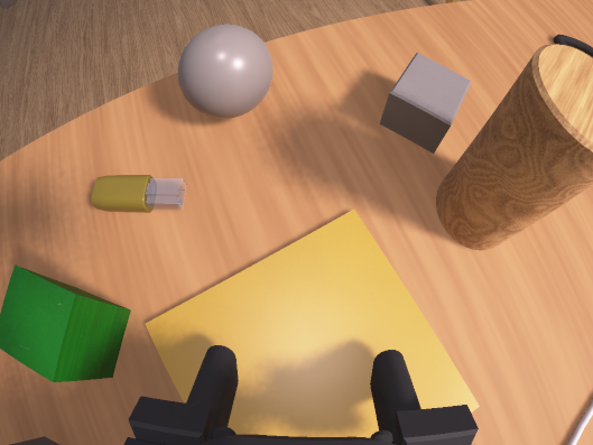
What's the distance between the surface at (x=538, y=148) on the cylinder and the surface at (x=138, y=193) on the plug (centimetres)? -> around 14.3 cm
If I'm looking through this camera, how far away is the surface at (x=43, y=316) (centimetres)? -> around 9.6 cm
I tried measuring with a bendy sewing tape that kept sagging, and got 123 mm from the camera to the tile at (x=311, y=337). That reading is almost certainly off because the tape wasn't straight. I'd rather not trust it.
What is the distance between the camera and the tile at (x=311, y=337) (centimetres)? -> around 13 cm
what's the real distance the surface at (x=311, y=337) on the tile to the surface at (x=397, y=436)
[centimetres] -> around 5.5 cm
